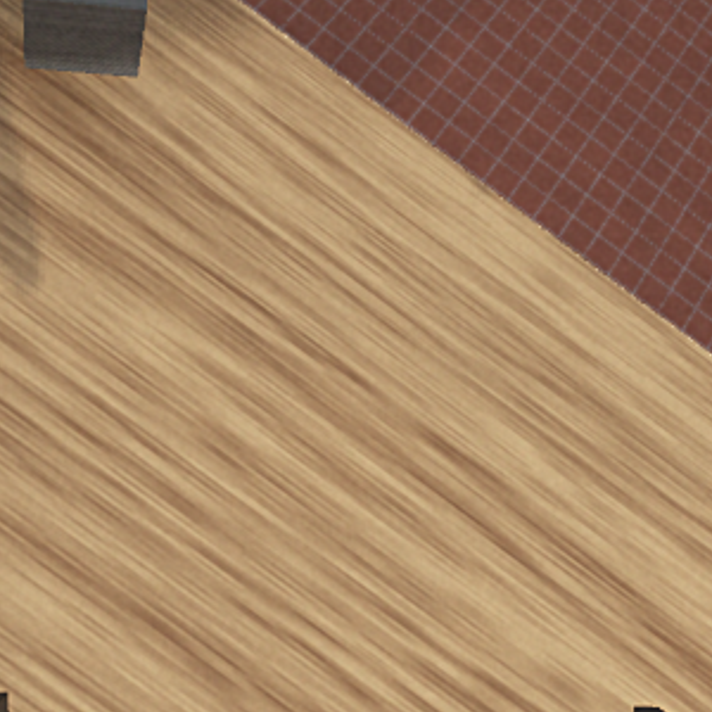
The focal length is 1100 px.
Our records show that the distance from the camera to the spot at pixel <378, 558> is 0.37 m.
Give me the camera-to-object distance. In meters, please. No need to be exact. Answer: 0.37
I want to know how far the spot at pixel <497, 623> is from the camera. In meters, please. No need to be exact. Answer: 0.37
